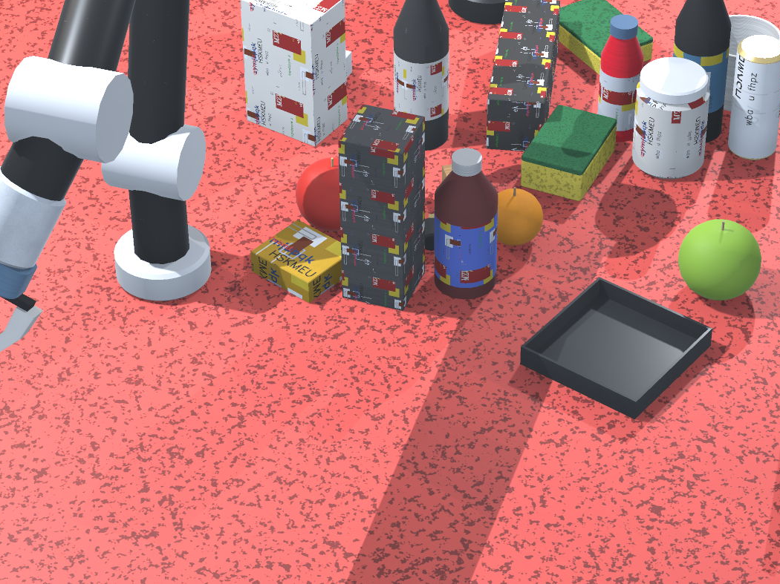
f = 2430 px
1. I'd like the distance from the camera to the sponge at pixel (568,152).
2.61 m
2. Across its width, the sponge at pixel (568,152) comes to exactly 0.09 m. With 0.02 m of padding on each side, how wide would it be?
0.13 m
